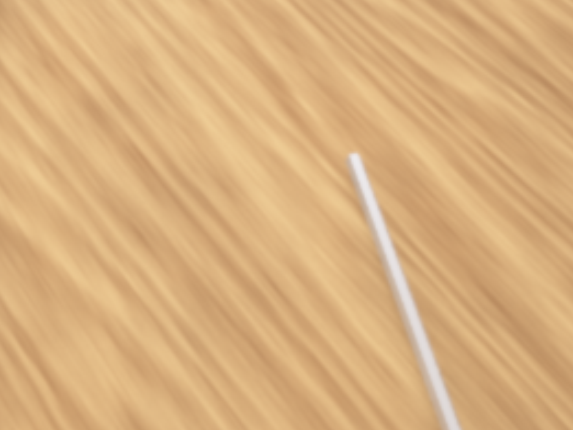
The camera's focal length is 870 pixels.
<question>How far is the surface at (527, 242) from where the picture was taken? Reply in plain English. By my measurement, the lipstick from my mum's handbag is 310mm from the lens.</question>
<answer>The depth is 181mm.</answer>
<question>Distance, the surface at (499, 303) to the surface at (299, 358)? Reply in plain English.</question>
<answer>Close to 42mm.</answer>
